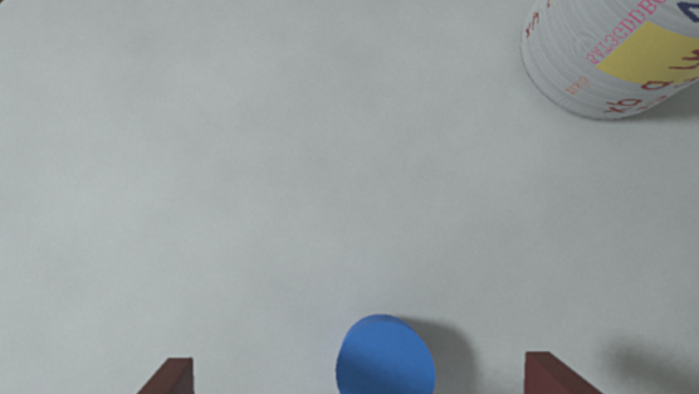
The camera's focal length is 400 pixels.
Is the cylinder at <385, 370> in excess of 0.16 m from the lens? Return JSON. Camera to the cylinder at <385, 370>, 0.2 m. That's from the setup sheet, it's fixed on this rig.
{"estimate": true}

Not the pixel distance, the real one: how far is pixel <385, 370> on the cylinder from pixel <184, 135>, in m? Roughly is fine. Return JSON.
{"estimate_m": 0.2}

